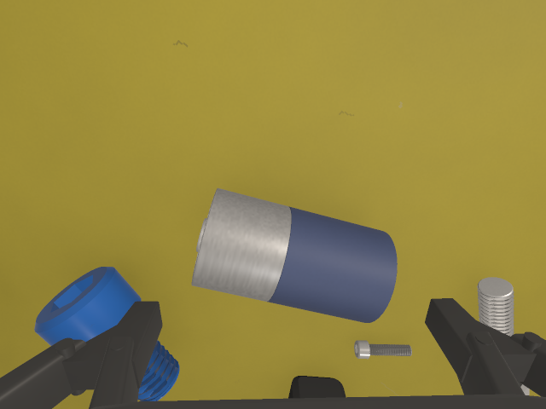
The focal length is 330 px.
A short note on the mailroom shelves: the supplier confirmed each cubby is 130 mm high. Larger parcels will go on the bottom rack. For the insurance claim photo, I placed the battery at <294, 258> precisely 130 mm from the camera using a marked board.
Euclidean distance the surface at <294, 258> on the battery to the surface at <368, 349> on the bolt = 104 mm
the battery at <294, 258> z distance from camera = 130 mm
